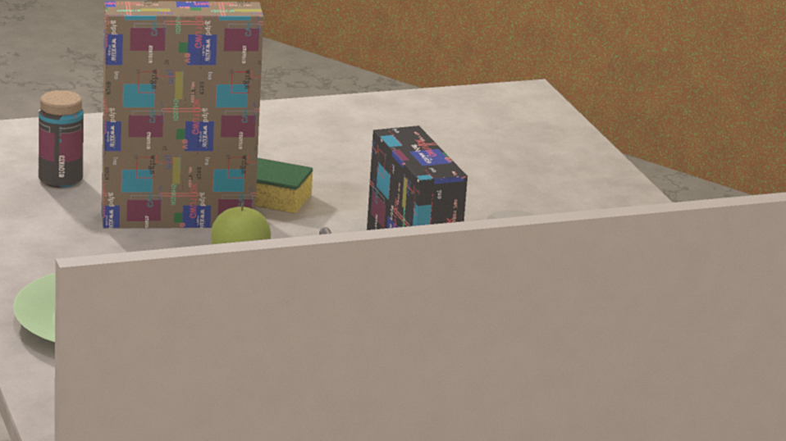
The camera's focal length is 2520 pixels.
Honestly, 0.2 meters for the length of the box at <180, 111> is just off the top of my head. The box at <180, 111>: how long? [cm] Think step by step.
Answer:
Depth ≈ 326.6 cm
Edge pixels: (180, 227), (183, 2)
Size in the image = √((183 - 180)² + (227 - 2)²) = 225 px
Real size = depth · size in the image / focal length = 326.6 · 225 / 2520 = 29.2 cm
